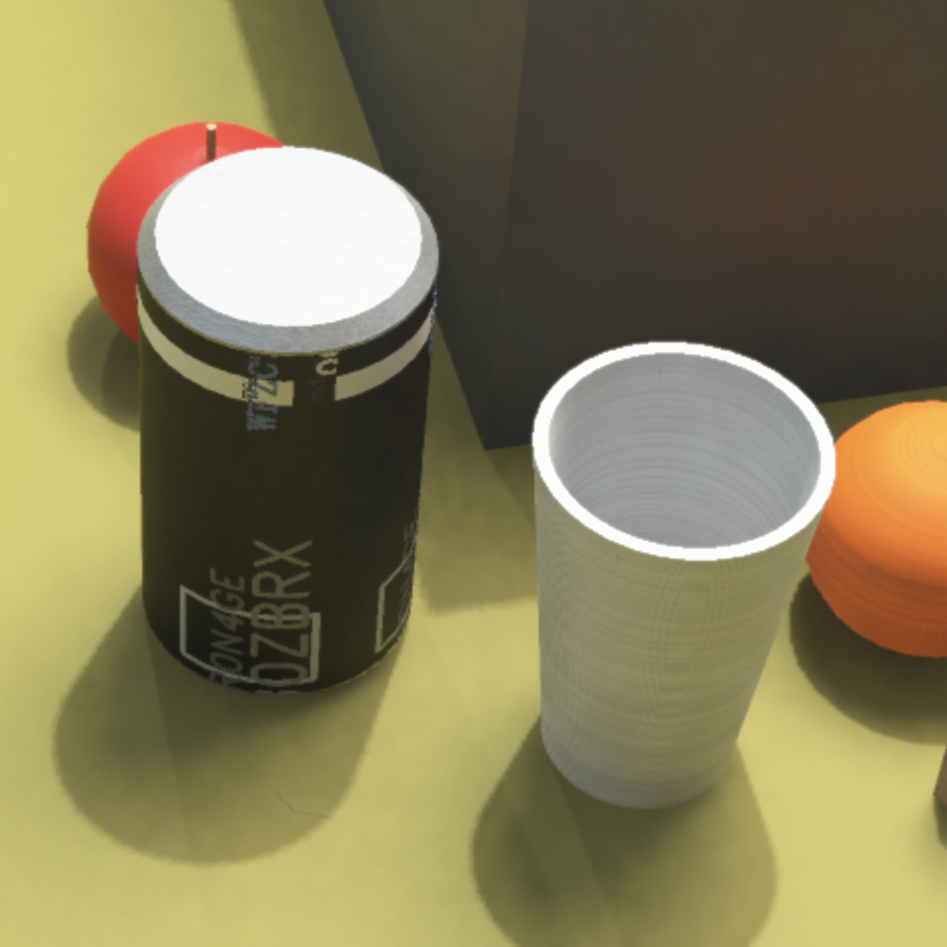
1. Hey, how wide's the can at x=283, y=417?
about 6.4 centimeters
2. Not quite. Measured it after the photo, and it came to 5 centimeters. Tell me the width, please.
5 centimeters
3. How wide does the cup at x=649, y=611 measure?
about 4.5 centimeters
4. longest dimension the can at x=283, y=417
about 10.3 centimeters
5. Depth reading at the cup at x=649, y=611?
about 51.8 centimeters
